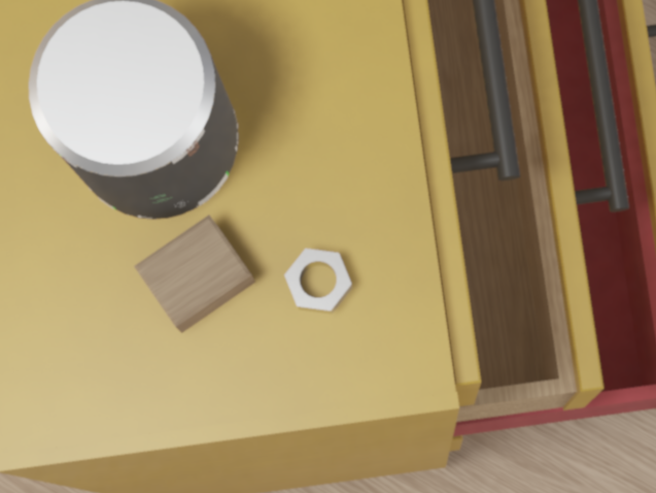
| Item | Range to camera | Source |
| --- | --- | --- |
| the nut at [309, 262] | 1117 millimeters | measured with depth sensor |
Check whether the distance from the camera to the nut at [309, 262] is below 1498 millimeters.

yes

